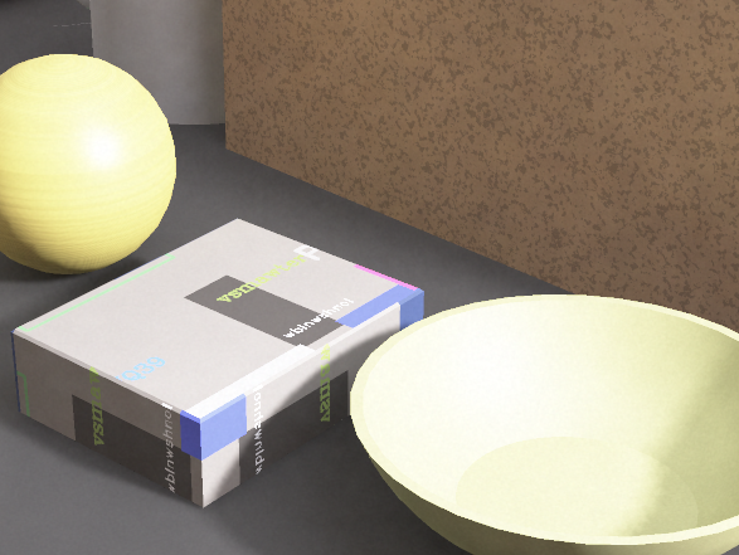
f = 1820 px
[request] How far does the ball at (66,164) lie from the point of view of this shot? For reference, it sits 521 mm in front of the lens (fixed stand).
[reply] 521 mm
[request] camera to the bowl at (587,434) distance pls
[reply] 477 mm
